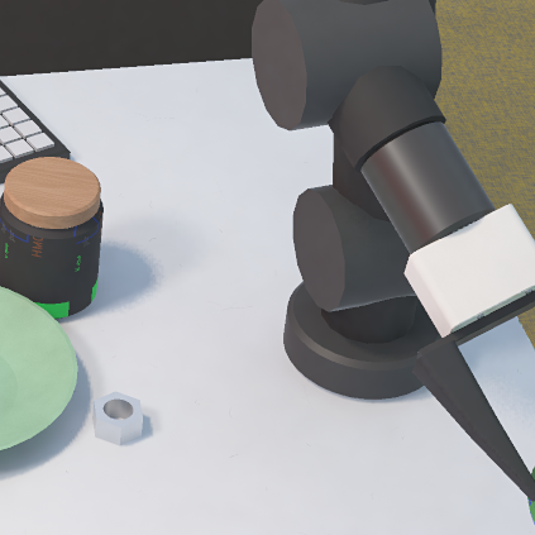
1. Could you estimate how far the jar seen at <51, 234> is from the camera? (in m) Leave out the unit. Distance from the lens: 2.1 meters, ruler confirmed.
2.1
